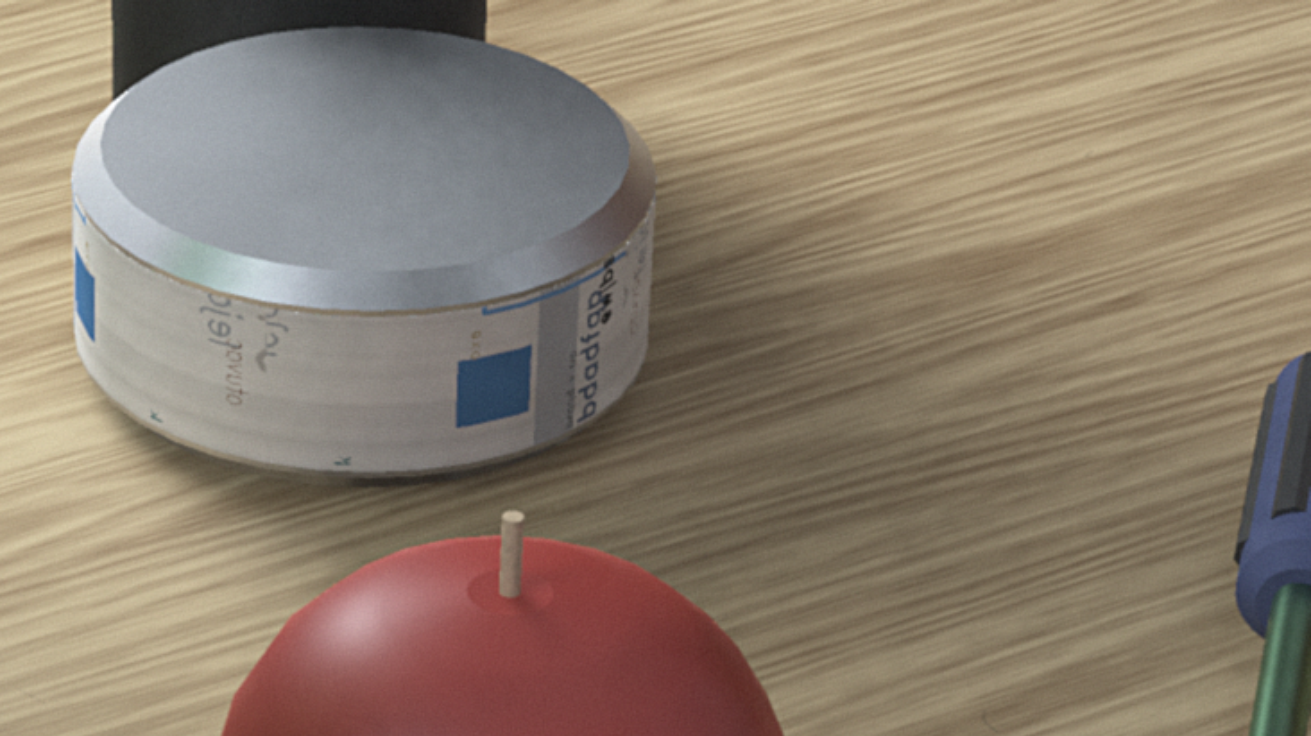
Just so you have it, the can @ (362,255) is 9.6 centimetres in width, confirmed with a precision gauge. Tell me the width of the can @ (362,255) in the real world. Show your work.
Real size = 9.6 cm, as given
No estimate is needed, so the answer is 9.6 cm.
